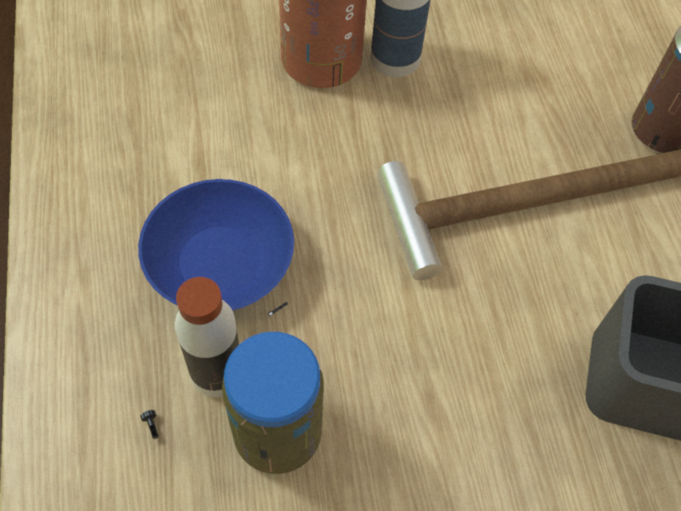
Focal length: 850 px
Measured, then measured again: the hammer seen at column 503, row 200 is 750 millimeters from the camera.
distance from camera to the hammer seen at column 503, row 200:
750 millimeters
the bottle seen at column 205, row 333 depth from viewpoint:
582 millimeters
